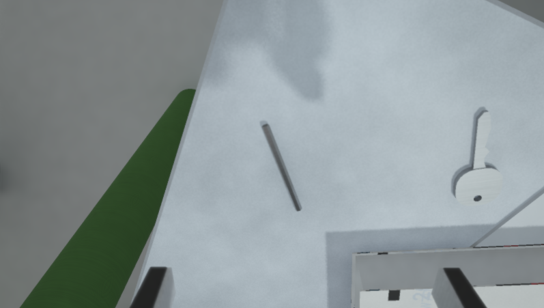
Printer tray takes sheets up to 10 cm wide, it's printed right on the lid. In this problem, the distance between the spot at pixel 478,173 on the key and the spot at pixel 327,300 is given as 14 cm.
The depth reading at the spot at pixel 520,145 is 20 cm.
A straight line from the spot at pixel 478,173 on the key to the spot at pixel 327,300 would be 14 cm long.
